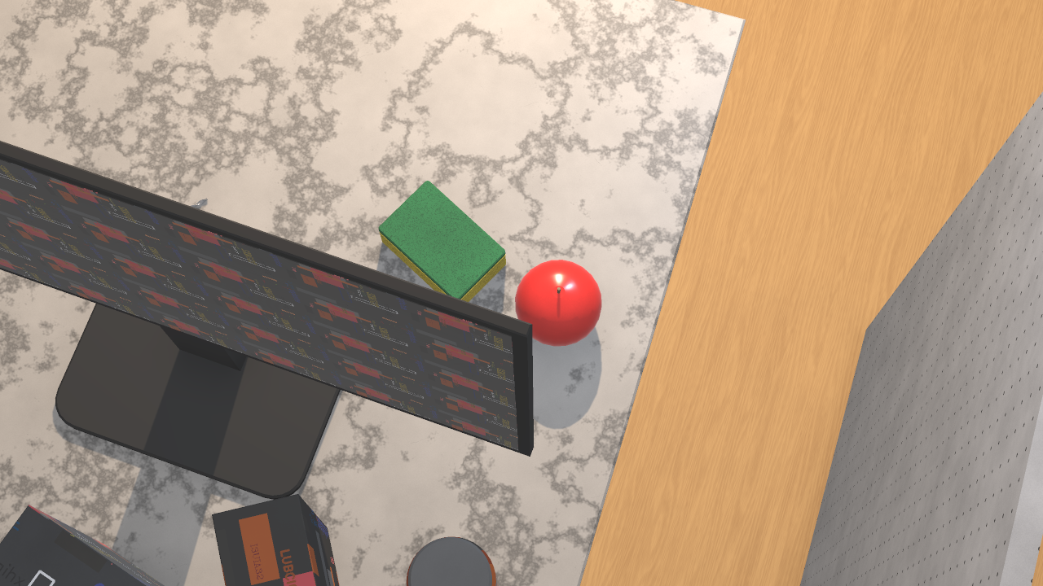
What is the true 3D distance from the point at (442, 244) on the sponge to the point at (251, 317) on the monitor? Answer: About 314 millimetres.
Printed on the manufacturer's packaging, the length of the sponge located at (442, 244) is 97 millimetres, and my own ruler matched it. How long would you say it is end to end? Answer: 97 millimetres.
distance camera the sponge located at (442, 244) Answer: About 1394 millimetres.
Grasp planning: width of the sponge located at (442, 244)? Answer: About 63 millimetres.
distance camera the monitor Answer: About 1107 millimetres.
